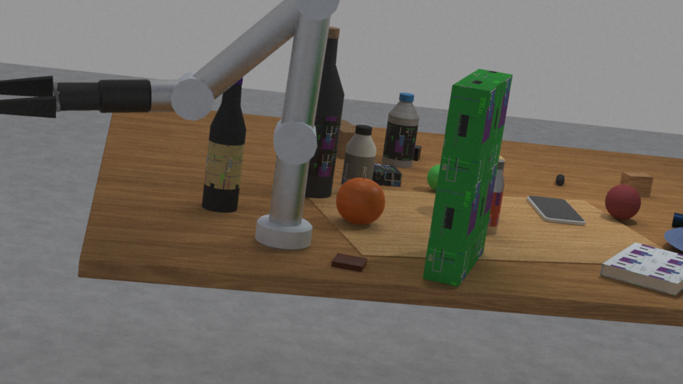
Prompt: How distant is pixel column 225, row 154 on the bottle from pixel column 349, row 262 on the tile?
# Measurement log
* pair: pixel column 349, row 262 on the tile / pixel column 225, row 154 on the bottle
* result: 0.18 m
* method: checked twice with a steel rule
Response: 0.18 m.

